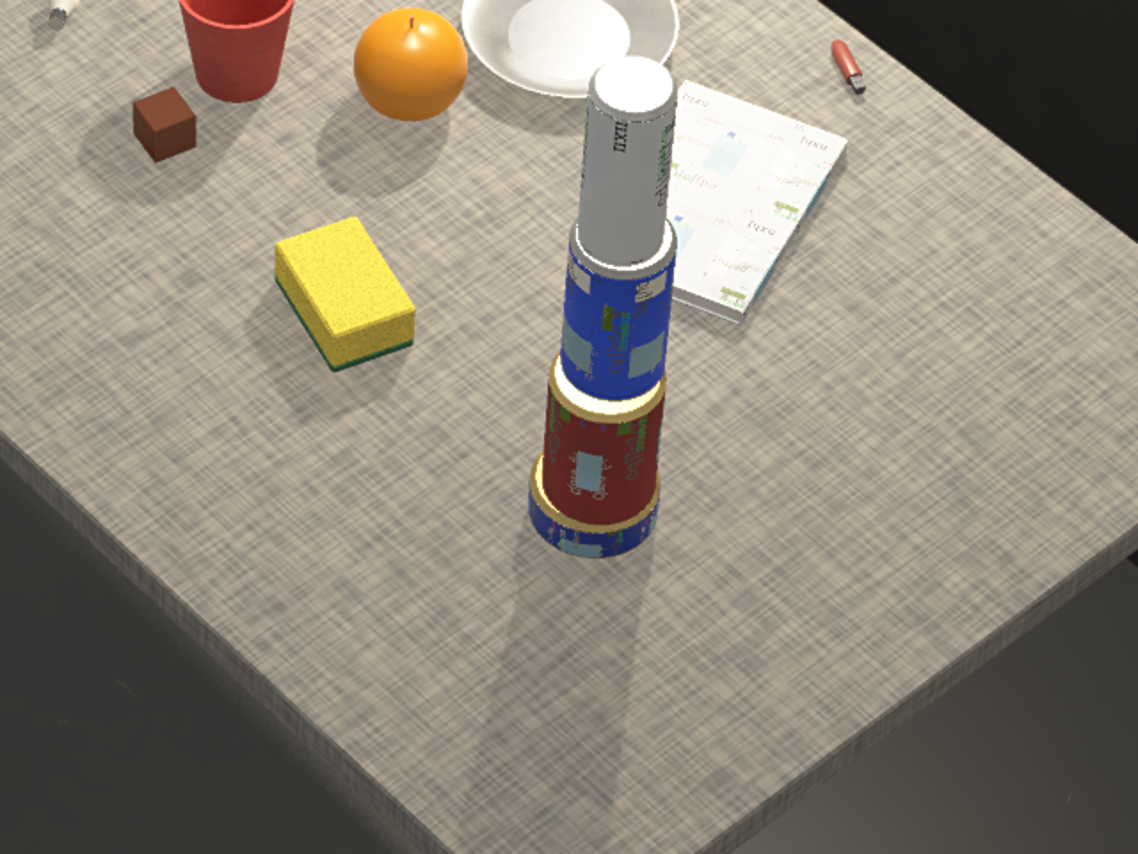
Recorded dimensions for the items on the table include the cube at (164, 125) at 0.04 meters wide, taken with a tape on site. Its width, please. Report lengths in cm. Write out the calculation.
Real size ≈ 4.0 cm, as given
So the width is 4.0 cm.
